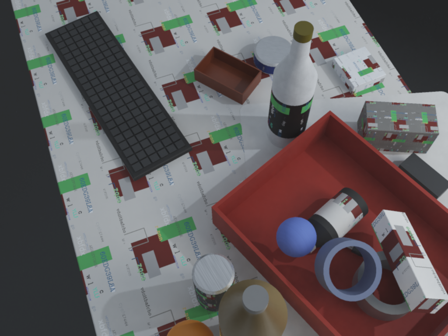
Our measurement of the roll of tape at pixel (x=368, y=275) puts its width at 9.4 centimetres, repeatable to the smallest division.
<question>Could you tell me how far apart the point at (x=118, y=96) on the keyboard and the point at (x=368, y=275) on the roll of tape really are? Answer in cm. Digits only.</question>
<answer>55</answer>
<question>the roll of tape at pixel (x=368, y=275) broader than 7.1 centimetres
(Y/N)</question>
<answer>Y.</answer>
